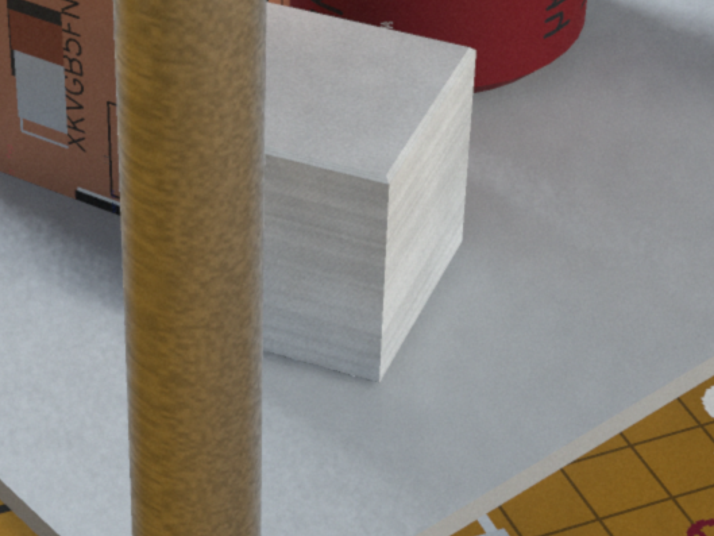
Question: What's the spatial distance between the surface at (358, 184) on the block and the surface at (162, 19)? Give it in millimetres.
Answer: 130

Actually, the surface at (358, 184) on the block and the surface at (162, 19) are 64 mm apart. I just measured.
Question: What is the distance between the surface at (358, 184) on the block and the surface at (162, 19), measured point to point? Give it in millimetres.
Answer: 64

